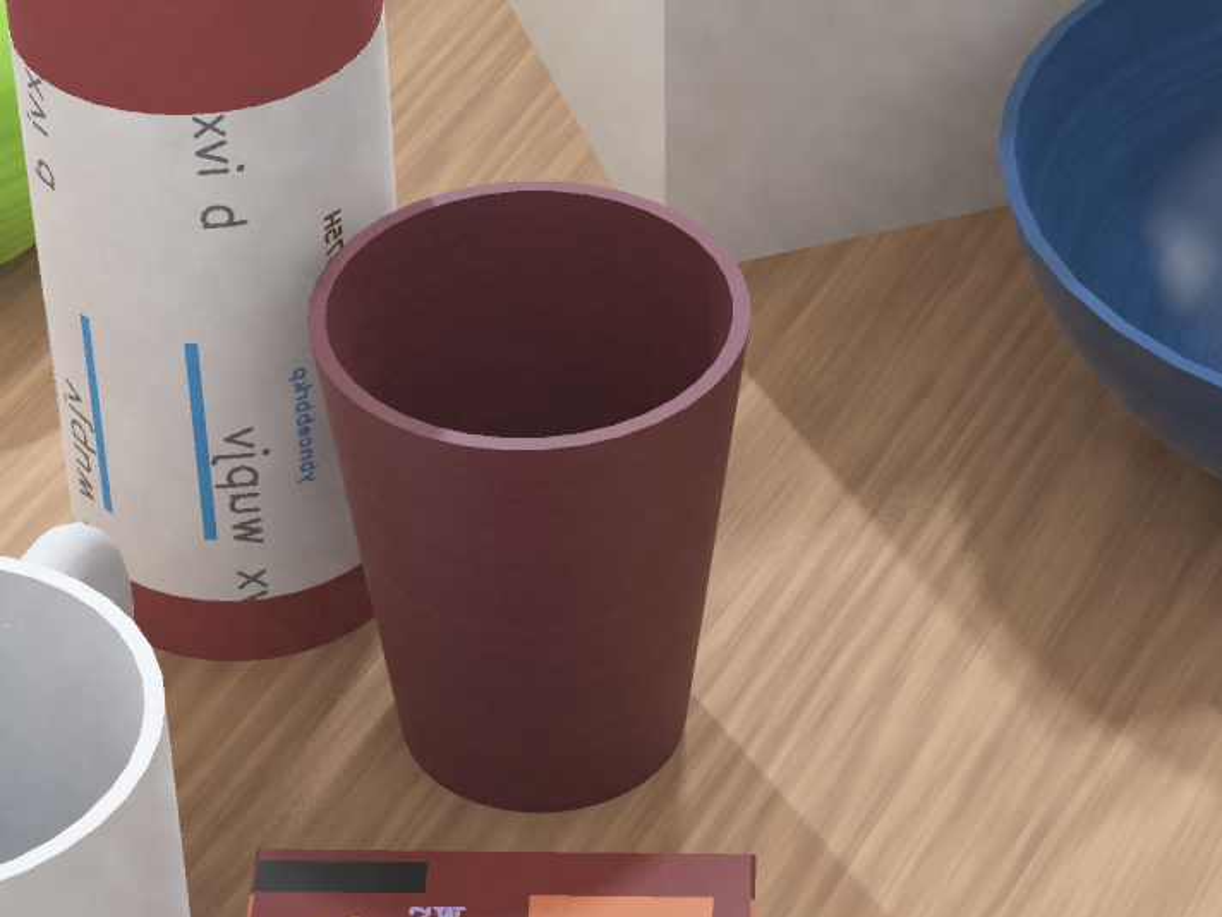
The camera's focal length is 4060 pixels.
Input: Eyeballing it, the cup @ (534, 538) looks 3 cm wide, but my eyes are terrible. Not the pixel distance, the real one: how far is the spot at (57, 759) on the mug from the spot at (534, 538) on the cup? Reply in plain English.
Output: The distance is about 8.7 cm.
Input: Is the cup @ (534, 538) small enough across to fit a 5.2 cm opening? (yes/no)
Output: No
